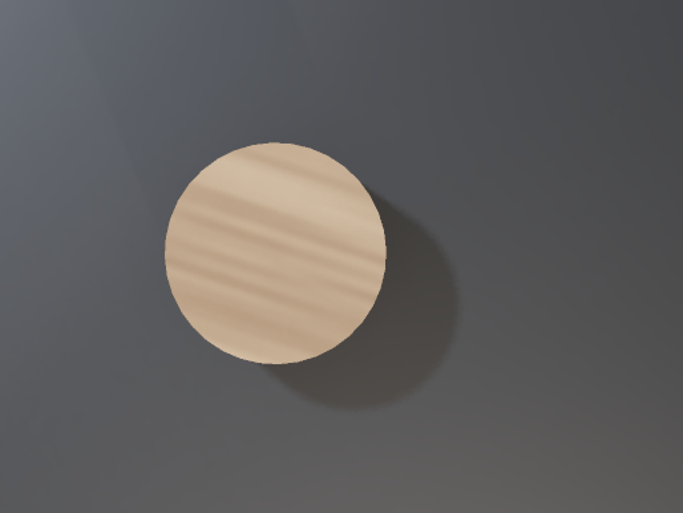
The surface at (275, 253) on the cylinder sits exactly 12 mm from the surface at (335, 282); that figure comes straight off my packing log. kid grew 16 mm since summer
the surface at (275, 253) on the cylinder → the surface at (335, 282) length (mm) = 12
